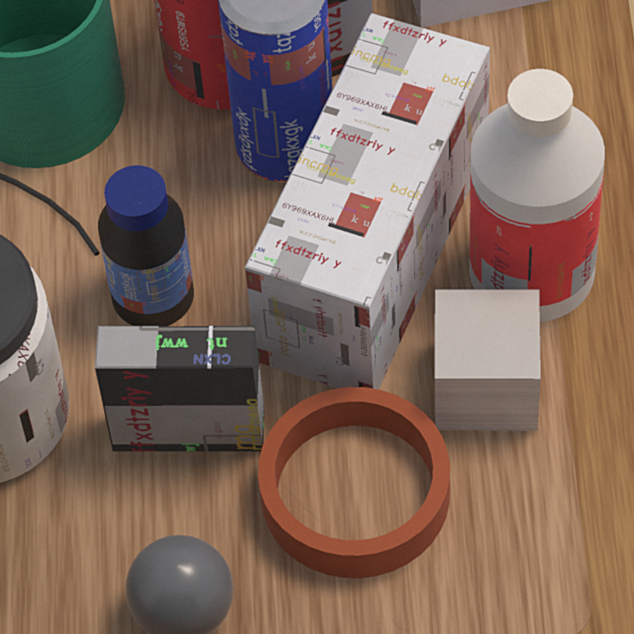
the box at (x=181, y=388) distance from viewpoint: 1.29 m
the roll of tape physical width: 0.09 m
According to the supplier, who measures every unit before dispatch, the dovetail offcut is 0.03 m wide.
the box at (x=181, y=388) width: 0.08 m
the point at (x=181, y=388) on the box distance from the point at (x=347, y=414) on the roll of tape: 0.09 m
